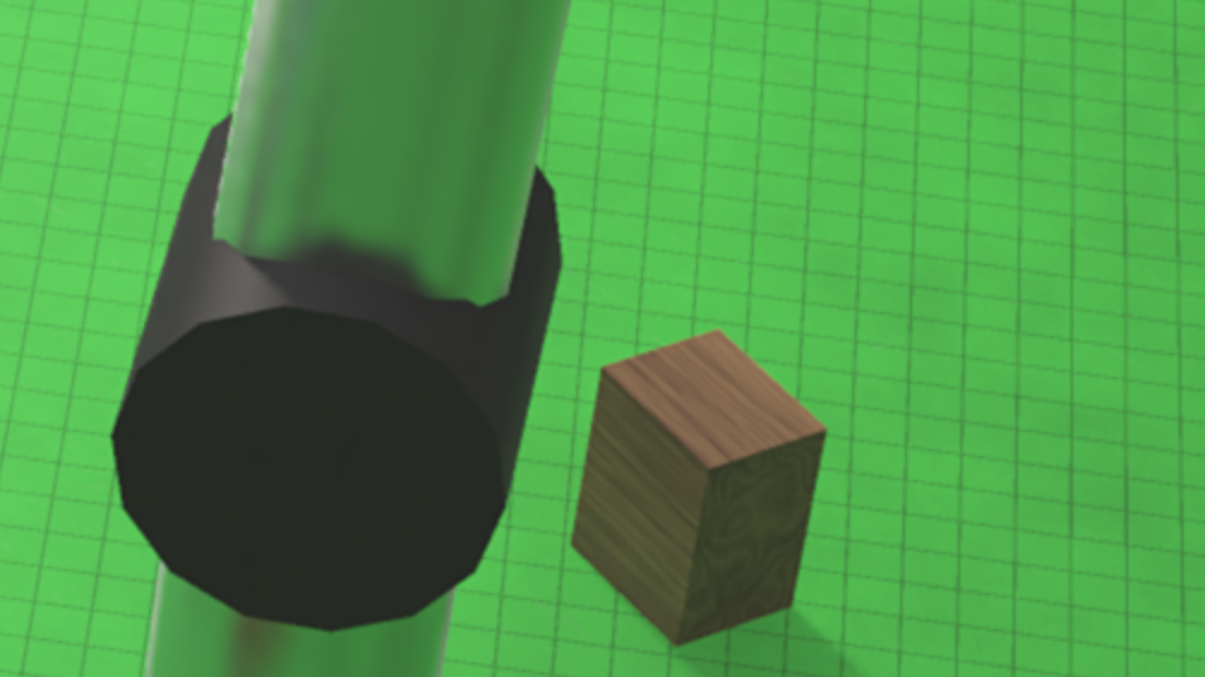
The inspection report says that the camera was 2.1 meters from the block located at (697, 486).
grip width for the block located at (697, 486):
0.06 meters
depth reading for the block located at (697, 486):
2.1 meters
